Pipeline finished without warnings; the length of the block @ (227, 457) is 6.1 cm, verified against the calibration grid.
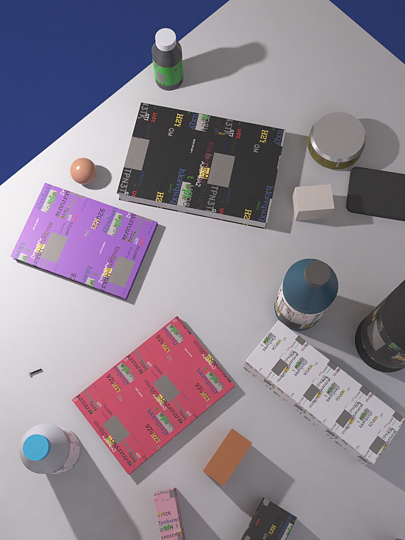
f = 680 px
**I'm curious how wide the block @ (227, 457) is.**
2.9 cm

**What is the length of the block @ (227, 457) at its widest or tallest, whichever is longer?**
6.1 cm

